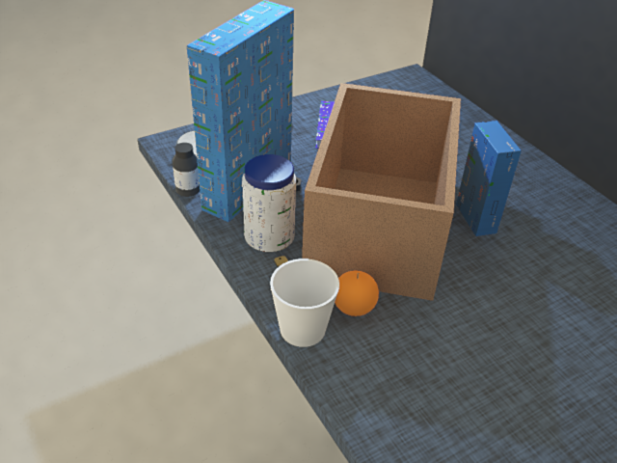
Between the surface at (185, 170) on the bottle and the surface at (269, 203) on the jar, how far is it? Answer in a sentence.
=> From the surface at (269, 203) on the jar to the surface at (185, 170) on the bottle it is 20.8 centimetres.
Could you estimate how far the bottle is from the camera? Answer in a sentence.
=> The distance from the camera to the bottle is 111.8 centimetres.
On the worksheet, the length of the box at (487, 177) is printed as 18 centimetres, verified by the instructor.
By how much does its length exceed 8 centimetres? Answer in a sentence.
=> That would be 10 centimetres.
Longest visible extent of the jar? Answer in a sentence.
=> The span of the jar along its longest direction is 14.9 centimetres.
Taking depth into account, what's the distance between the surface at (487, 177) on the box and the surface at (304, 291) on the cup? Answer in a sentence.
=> The vector from the surface at (487, 177) on the box to the surface at (304, 291) on the cup has a length of 33.9 centimetres.
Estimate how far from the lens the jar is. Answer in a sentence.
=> The distance from the camera to the jar is 97.7 centimetres.
